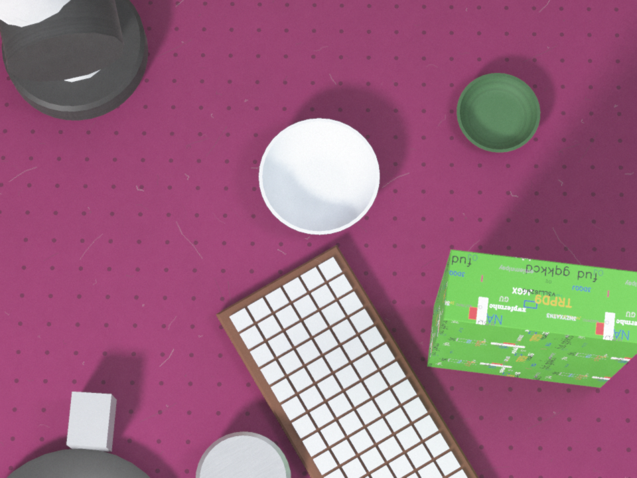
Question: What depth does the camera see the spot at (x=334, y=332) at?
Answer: 1.47 m

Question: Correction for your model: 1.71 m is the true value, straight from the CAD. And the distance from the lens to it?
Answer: 1.71 m

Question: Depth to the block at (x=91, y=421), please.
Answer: 1.66 m

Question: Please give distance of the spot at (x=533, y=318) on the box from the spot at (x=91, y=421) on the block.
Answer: 0.49 m

